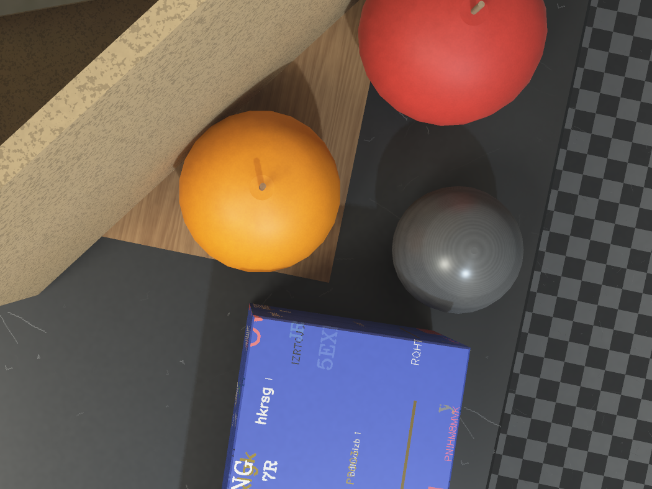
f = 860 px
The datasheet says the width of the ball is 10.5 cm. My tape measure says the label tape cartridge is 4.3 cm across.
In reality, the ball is 10.5 cm wide.
